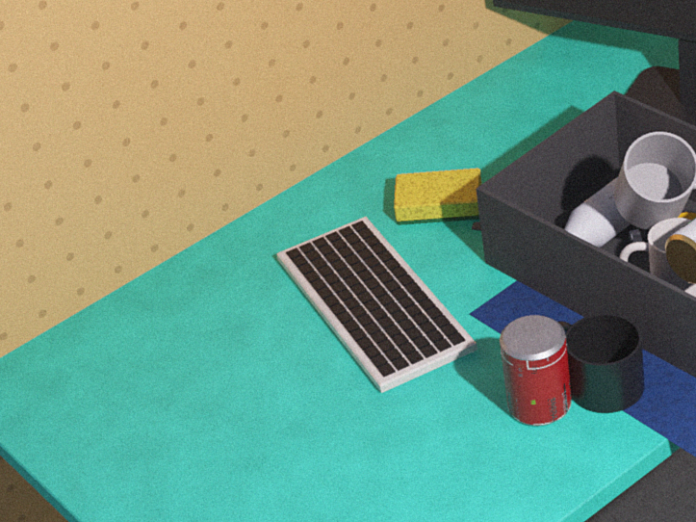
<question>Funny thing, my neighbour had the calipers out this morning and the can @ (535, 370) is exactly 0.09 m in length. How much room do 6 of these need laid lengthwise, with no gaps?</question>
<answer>0.54 m</answer>
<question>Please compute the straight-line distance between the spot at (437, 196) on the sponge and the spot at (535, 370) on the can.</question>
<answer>0.31 m</answer>
